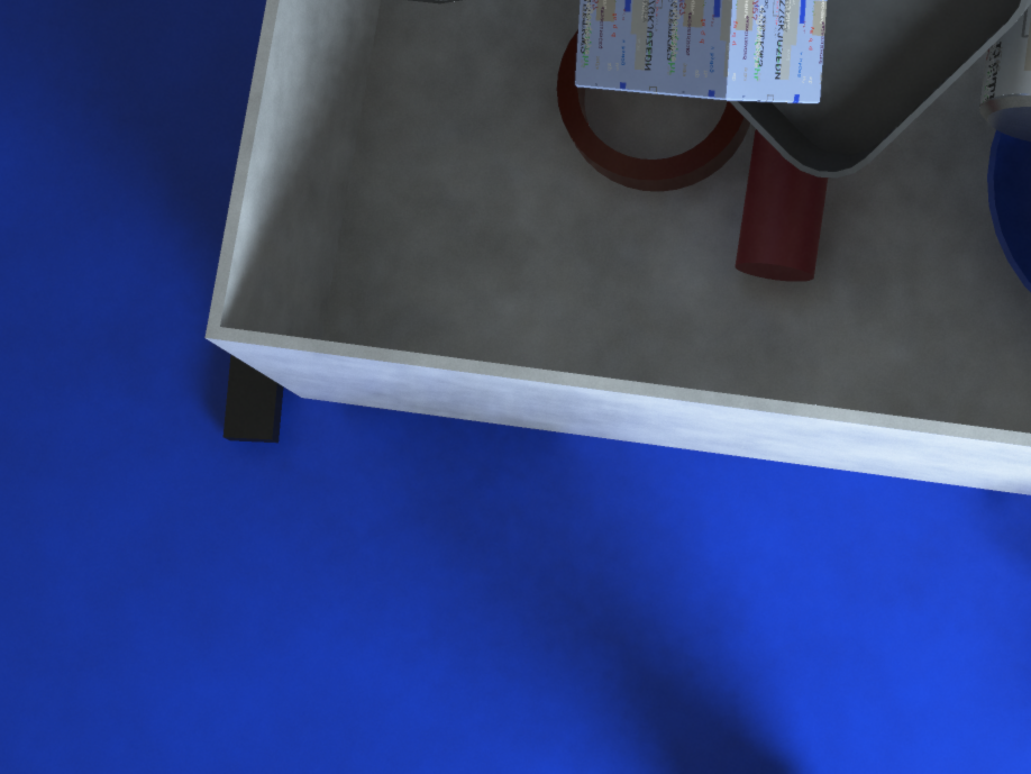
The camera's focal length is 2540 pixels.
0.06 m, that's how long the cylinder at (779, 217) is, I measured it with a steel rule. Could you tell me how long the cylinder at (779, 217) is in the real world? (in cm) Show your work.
Physical size: about 6.0 cm (your figure)
Answer: 6.0 cm
